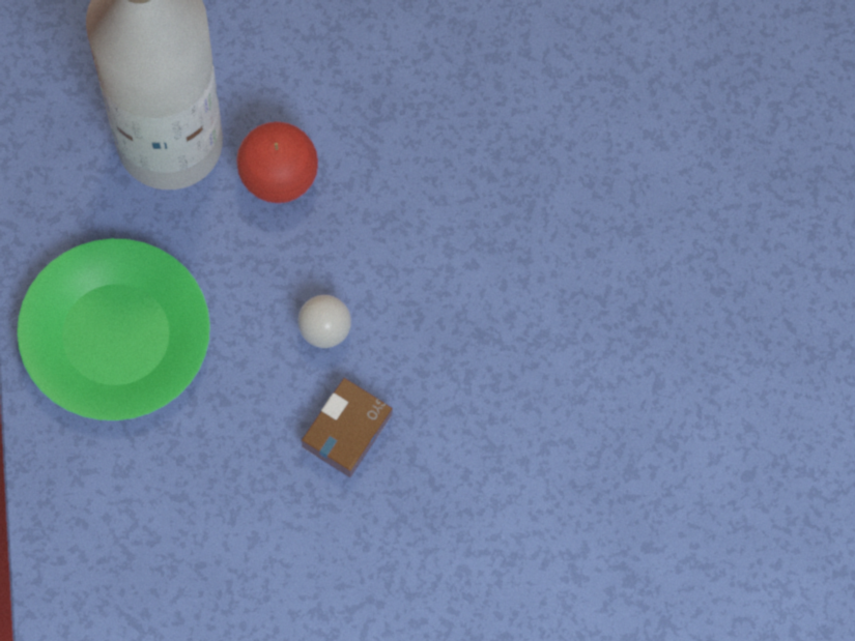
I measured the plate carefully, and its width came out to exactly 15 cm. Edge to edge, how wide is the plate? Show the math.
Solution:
True size = 15.0 cm (your figure)
There's nothing to calculate: the width is 15.0 cm.
